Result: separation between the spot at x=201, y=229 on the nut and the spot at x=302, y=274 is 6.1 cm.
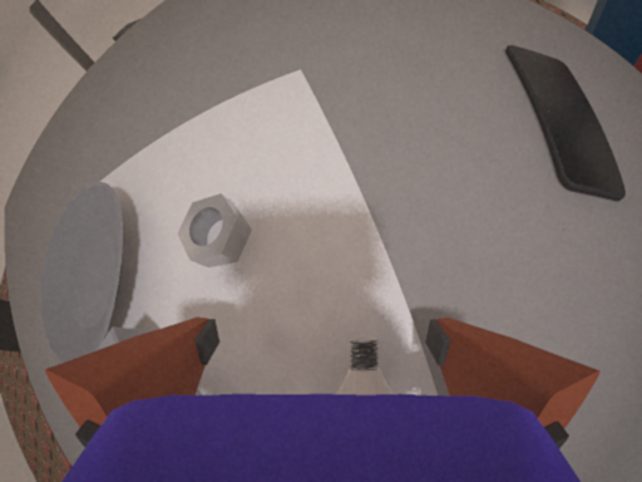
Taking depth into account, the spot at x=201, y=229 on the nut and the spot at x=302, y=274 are 6.1 cm apart.
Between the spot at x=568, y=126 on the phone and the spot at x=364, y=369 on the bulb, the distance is 19.8 cm.
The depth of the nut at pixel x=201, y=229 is 13.3 cm.
